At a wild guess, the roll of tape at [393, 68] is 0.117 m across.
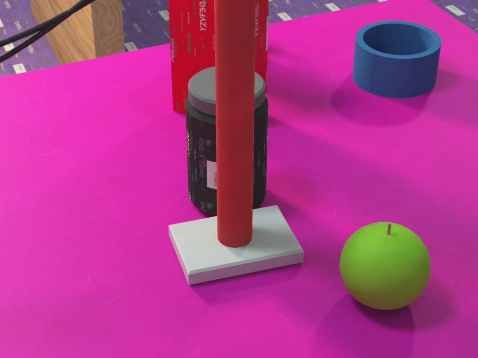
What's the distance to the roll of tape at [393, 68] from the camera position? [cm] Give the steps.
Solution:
True size ≈ 9.0 cm
Opposite edges: (353, 55), (438, 62)
Apparent size = √((438 − 353)² + (62 − 55)²) = 85 px
Focal length ≈ 930 px
Depth = focal length × true size / apparent size = 930 × 9.0 / 85 = 98.5 cm
